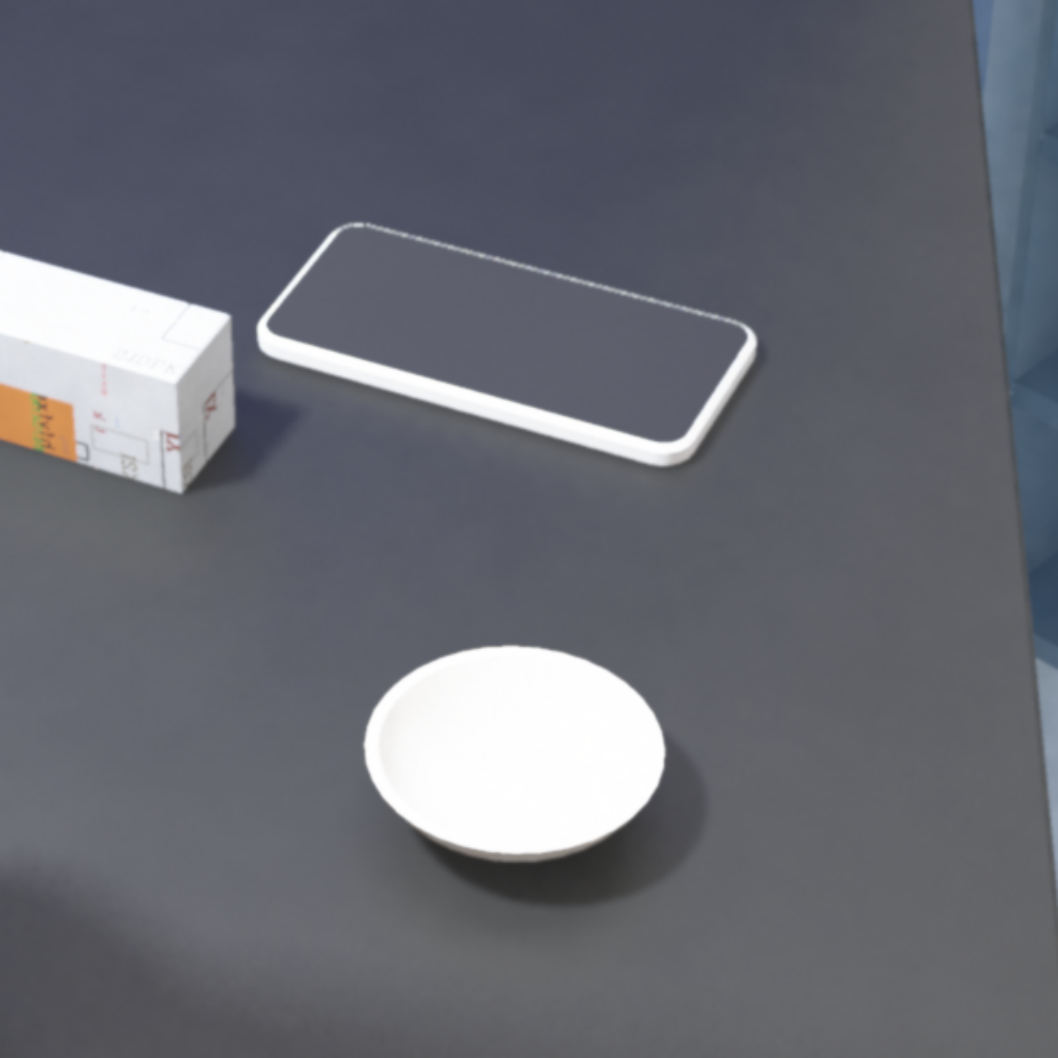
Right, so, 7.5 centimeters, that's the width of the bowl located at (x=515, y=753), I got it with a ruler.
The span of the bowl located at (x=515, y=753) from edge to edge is 7.5 centimeters.
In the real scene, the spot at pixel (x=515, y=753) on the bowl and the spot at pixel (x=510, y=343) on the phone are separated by 17.2 centimeters, point to point.
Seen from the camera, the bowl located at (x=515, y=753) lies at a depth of 98.1 centimeters.
